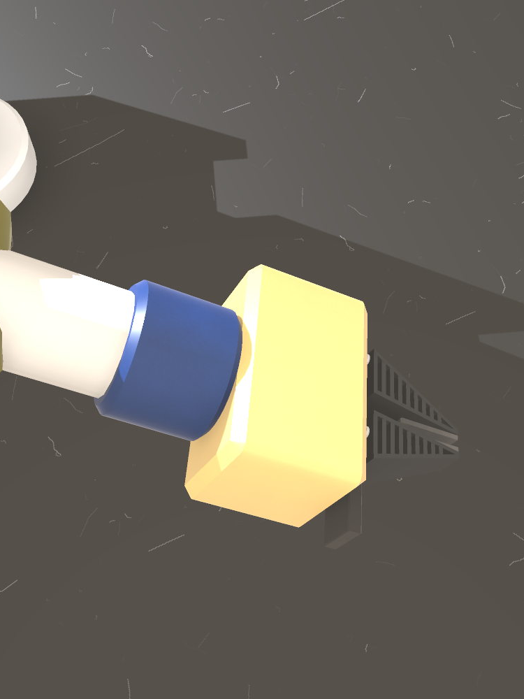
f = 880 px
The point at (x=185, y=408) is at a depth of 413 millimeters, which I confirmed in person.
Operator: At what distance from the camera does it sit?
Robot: It's 413 millimeters, as stated.
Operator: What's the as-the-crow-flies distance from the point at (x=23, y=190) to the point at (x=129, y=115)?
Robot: 148 millimeters
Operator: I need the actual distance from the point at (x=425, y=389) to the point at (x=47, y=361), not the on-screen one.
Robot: It comes to 457 millimeters.
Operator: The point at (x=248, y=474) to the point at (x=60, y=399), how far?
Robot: 408 millimeters
